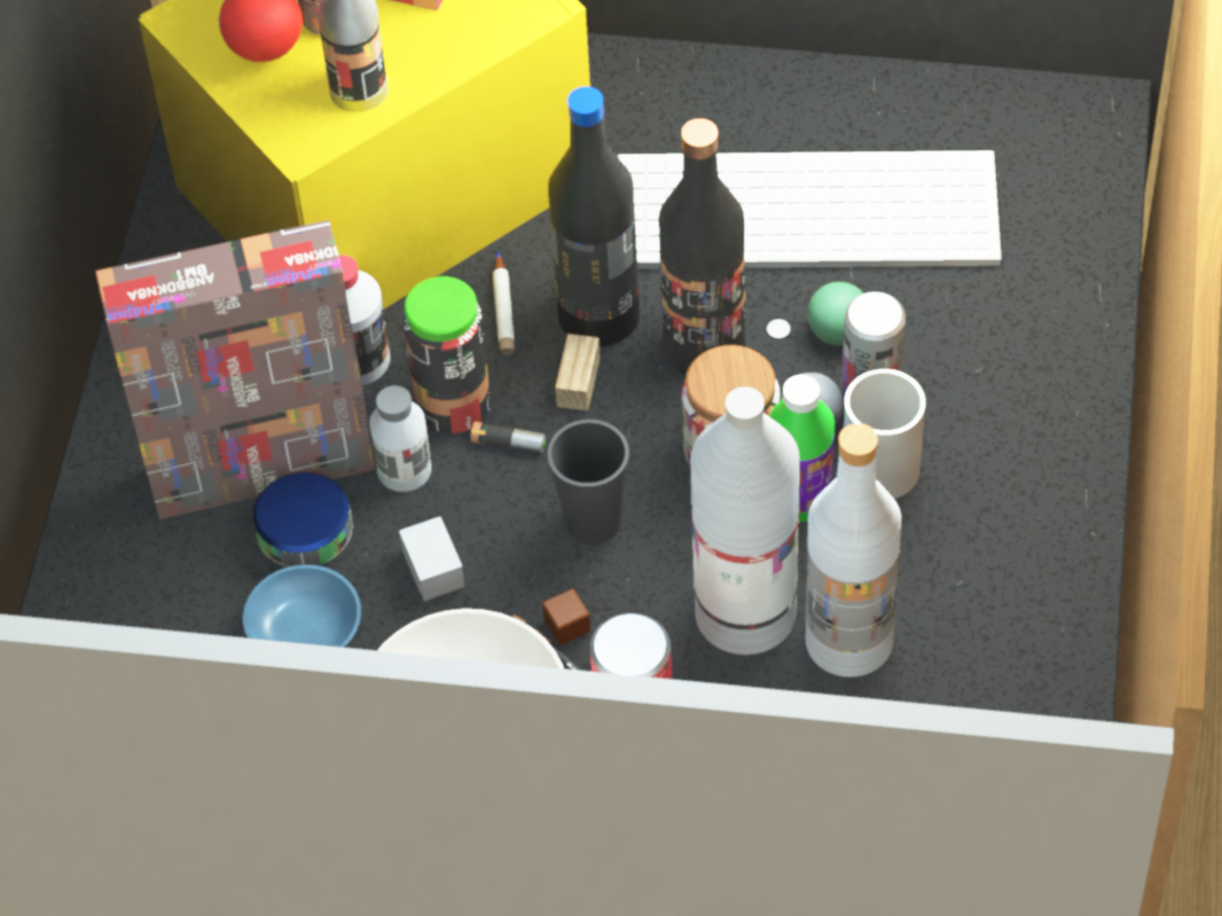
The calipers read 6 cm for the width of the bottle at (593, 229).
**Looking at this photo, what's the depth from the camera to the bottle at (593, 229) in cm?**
236 cm.

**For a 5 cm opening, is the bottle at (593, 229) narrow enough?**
No.

